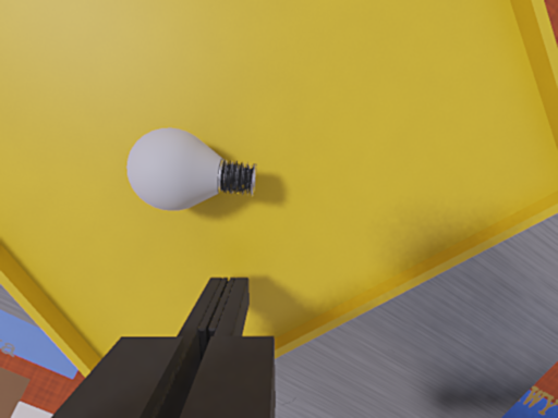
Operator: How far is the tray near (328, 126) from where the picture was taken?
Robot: 11.1 centimeters
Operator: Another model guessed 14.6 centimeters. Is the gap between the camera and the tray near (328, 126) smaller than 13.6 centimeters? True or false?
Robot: true
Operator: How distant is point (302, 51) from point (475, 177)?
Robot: 8.4 centimeters
